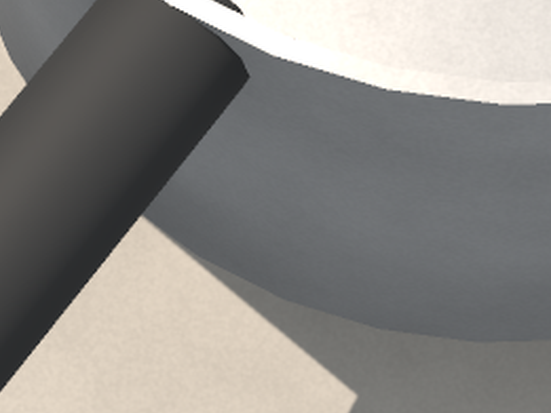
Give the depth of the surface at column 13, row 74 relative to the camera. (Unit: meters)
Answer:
0.649
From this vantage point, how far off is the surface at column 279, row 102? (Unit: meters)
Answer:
0.561
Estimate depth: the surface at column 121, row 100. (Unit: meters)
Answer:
0.542
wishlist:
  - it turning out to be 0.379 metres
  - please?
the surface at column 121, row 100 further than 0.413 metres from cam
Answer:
Yes.
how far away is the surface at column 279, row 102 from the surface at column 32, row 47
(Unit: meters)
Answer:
0.071
